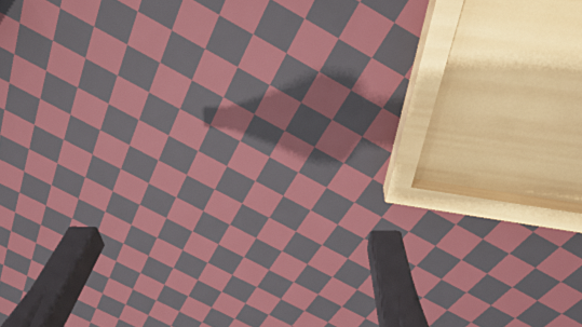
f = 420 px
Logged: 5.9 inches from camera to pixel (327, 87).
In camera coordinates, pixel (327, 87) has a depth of 5.9 inches.
